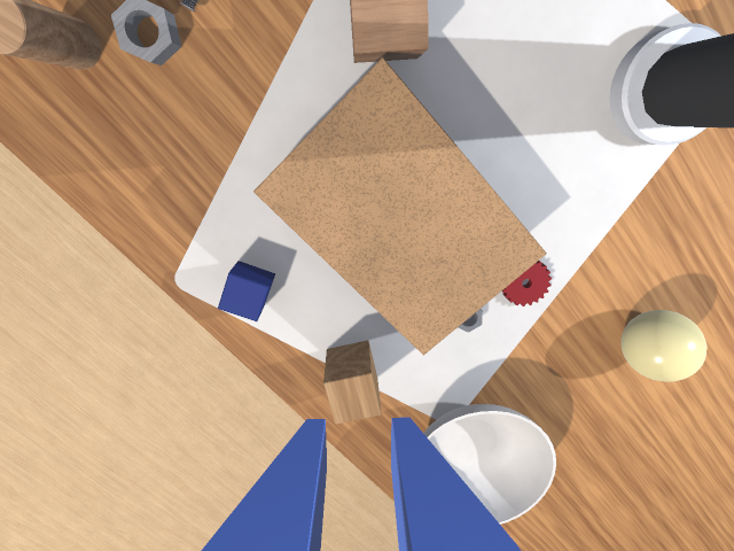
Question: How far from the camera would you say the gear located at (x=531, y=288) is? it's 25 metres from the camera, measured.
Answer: 25 metres can't be right. It looks like about 0.411 metres.

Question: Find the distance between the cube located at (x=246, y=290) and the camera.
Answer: 0.372 metres.

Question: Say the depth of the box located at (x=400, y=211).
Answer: 0.334 metres.

